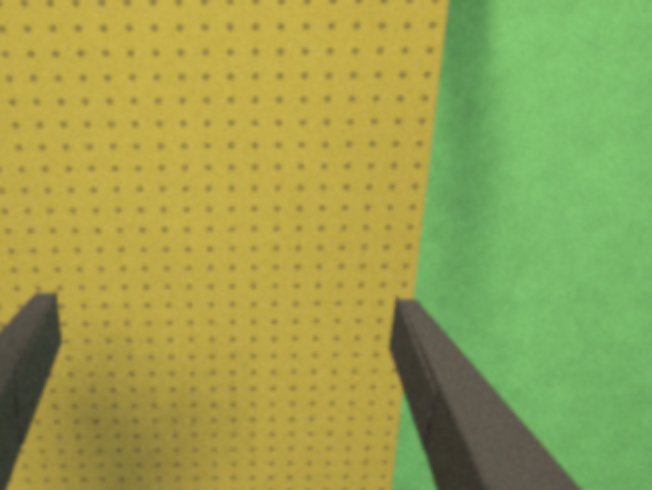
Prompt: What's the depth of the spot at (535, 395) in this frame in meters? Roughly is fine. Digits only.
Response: 1.73

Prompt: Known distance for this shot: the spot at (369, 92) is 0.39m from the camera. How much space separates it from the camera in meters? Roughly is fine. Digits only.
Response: 0.39

